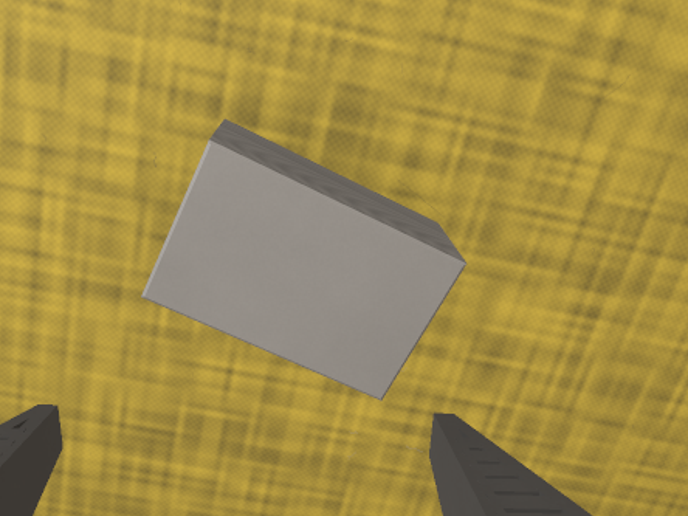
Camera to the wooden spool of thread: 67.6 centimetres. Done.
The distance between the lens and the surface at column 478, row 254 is 21.8 centimetres.
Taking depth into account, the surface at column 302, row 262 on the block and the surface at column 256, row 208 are 1.9 centimetres apart.
